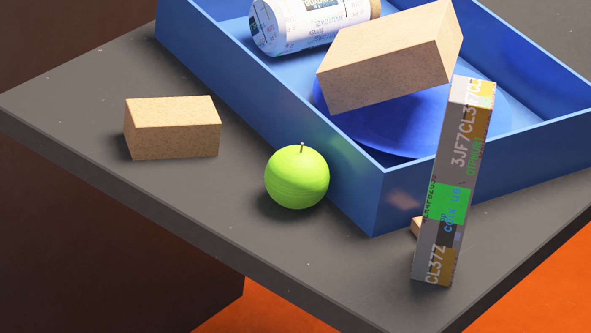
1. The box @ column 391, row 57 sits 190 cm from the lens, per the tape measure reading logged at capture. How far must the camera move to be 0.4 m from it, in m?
1.5
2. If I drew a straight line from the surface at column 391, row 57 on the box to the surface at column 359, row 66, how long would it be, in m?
0.04
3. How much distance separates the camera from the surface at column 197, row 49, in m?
2.06
